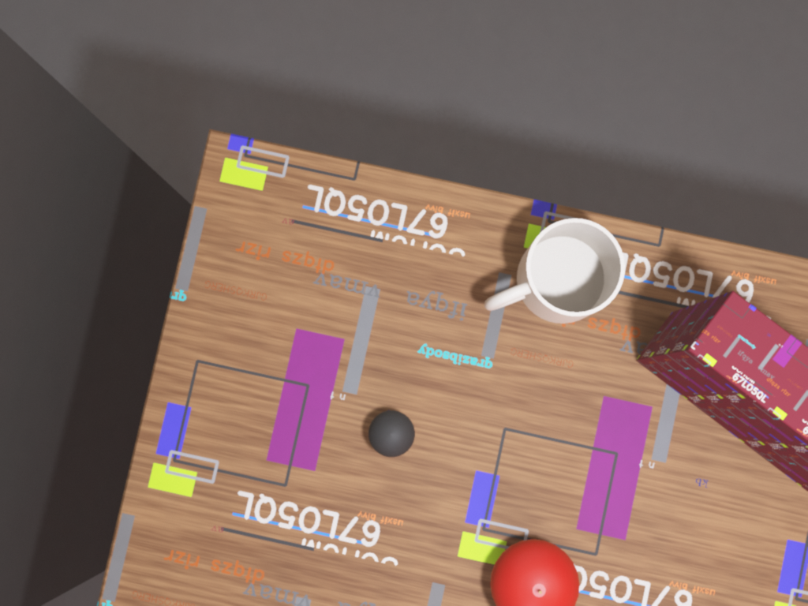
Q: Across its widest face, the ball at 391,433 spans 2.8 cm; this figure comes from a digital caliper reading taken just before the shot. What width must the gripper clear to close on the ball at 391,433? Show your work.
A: Real size = 2.8 cm (your figure)
So the width is 2.8 cm.
